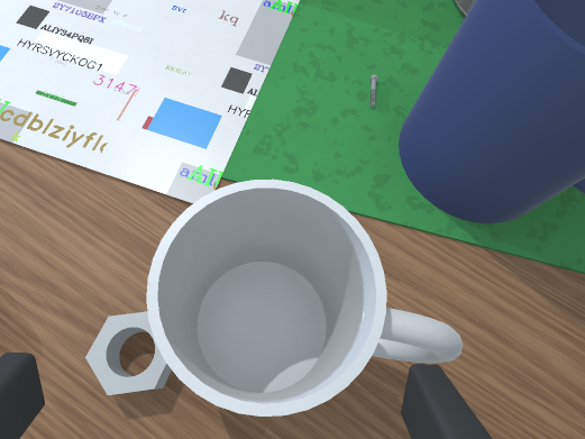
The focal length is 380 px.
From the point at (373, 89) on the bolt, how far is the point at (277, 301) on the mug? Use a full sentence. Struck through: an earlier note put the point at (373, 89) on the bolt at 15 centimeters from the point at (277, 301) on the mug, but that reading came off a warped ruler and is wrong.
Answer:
As the crow flies, the point at (373, 89) on the bolt to the point at (277, 301) on the mug is 14.1 centimeters.
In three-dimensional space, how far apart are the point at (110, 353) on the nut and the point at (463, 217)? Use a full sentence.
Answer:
Going straight from the point at (110, 353) on the nut to the point at (463, 217) covers 18.7 centimeters.
